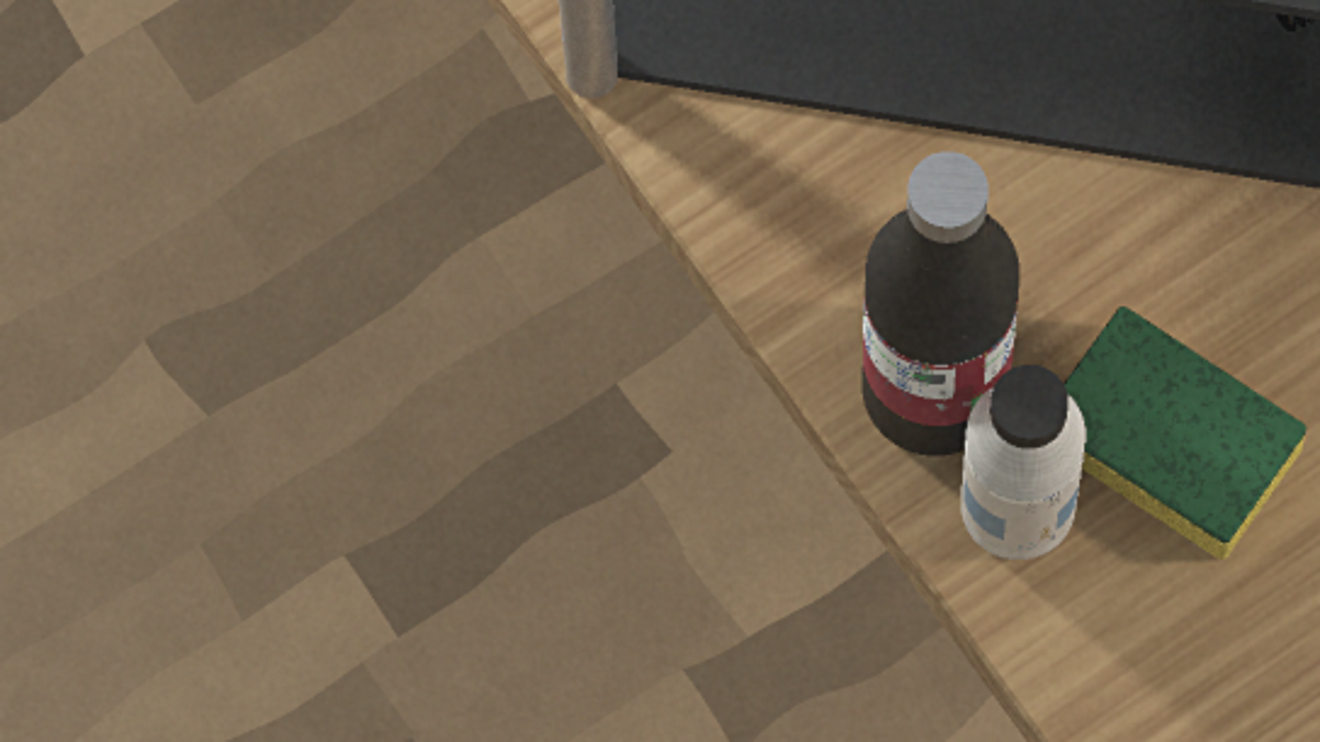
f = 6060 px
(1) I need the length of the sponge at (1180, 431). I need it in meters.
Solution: 0.09
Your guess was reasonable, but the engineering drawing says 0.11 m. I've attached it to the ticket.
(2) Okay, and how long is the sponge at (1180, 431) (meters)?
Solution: 0.11
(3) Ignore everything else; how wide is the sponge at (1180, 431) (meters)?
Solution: 0.08
